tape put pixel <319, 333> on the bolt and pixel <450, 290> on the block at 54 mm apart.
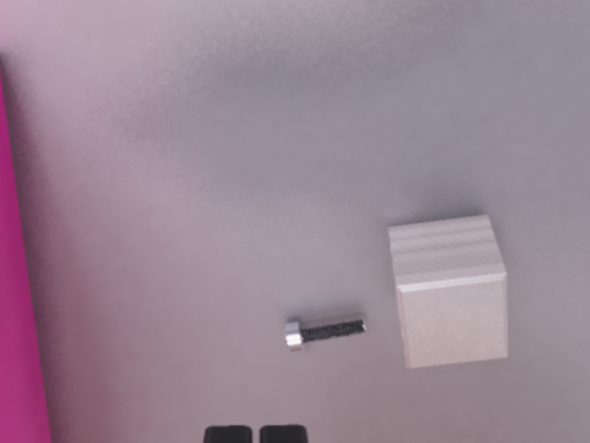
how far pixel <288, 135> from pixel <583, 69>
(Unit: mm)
77
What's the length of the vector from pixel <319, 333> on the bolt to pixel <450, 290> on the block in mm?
54
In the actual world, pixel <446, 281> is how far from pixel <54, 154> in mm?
110
